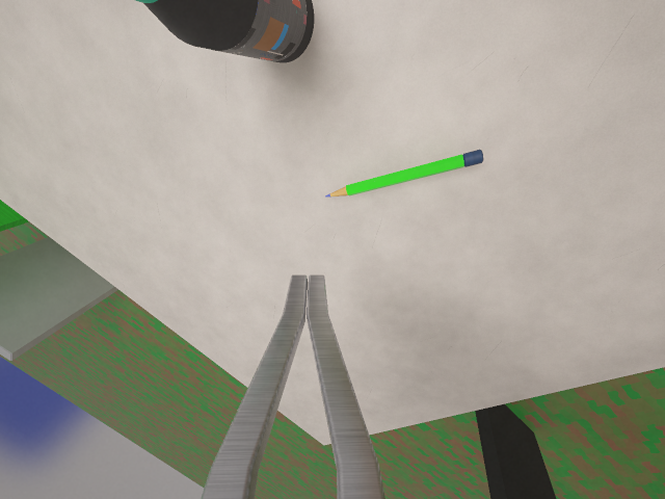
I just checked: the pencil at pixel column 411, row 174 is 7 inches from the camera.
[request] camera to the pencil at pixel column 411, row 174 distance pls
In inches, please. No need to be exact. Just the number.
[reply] 7
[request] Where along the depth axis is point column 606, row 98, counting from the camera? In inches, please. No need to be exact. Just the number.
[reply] 6
